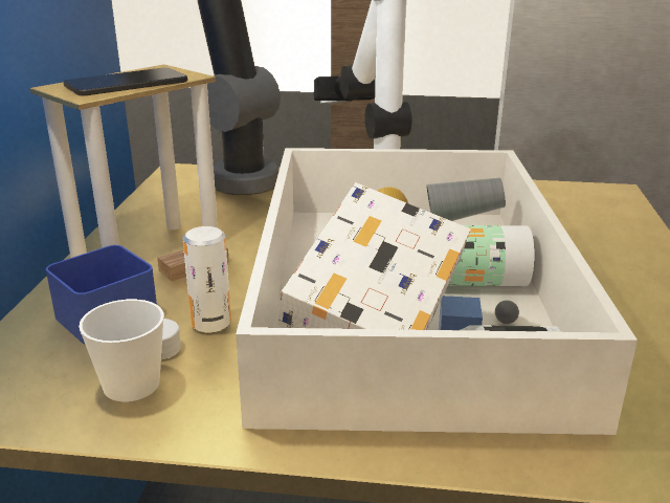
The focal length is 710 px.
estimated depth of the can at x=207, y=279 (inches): 35.1
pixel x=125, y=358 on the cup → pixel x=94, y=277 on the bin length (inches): 10.4
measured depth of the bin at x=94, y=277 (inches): 39.1
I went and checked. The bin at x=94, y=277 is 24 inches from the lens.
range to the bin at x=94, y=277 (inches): 24
